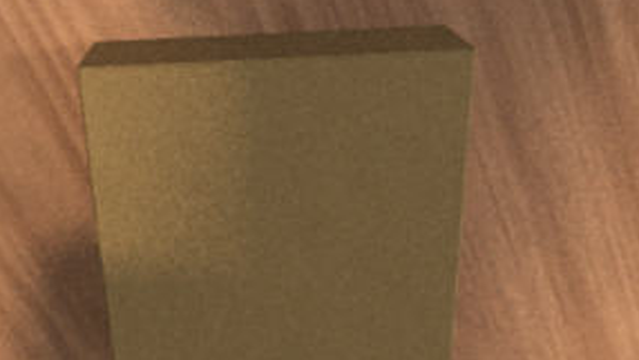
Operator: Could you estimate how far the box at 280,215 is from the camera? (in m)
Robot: 0.161
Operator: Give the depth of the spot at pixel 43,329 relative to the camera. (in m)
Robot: 0.195
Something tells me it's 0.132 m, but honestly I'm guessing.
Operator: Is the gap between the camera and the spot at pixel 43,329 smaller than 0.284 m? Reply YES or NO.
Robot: YES
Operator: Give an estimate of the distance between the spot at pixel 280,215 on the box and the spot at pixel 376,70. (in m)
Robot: 0.038
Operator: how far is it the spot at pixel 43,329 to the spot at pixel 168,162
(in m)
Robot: 0.076
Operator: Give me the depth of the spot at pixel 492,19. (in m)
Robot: 0.174
